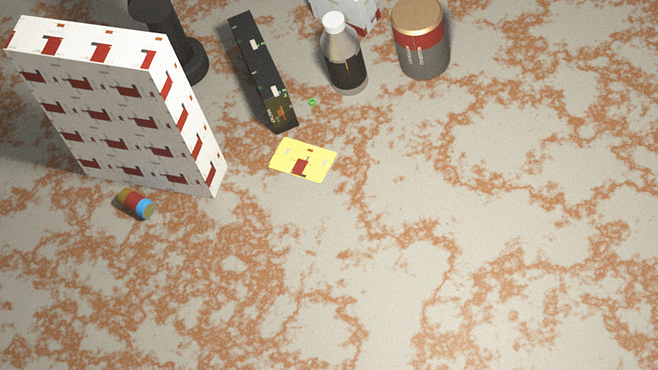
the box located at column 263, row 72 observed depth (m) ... 1.65
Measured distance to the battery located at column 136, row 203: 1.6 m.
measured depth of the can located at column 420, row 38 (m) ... 1.57
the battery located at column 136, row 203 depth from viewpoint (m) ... 1.6
